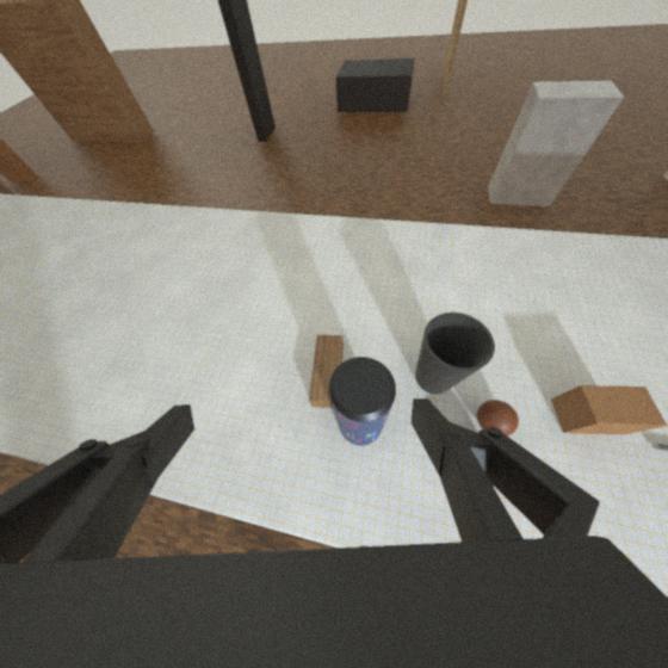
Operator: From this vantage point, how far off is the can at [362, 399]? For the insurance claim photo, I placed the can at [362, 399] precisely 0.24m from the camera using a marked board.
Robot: 0.24m
